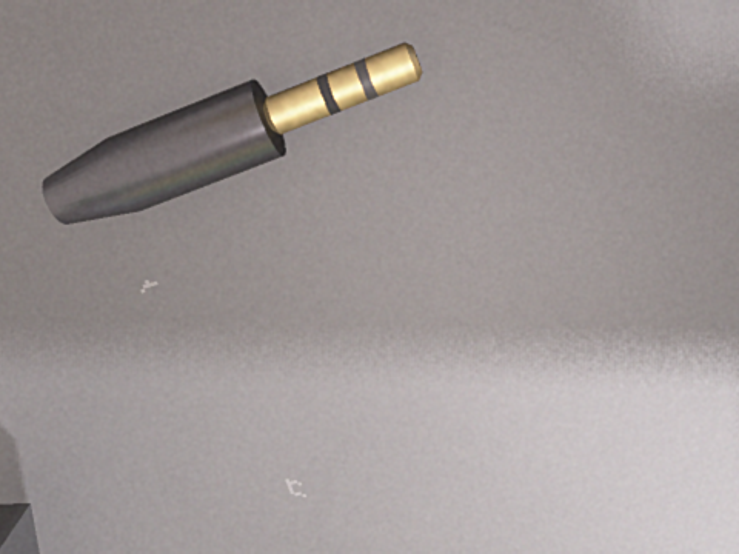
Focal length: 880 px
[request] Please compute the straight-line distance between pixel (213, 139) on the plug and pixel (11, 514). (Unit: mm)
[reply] 44 millimeters
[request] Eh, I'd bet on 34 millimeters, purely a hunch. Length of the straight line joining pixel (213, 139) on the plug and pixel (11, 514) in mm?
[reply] 44 millimeters
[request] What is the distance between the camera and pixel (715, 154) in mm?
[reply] 80 millimeters
